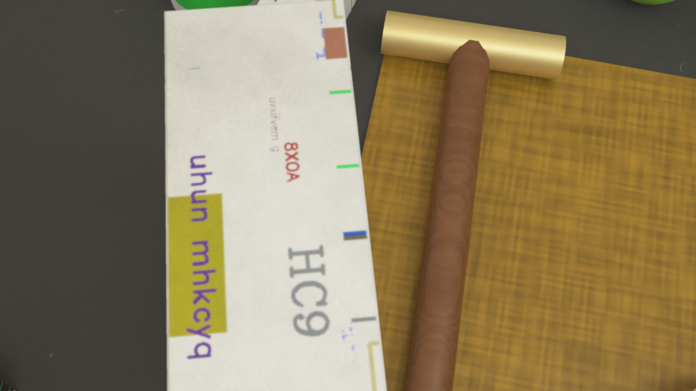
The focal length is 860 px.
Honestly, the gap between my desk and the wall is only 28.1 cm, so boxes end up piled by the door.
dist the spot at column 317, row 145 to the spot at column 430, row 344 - 20.2 cm
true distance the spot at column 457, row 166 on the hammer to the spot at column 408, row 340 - 10.1 cm
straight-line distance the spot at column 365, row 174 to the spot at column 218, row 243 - 26 cm
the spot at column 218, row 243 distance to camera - 25.9 cm
